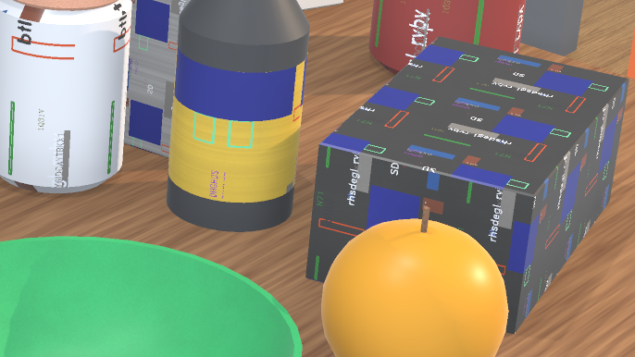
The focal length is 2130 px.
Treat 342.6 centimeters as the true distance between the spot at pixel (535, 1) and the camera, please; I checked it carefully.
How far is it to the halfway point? 171.3 centimeters
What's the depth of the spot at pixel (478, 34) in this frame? 125.2 centimeters
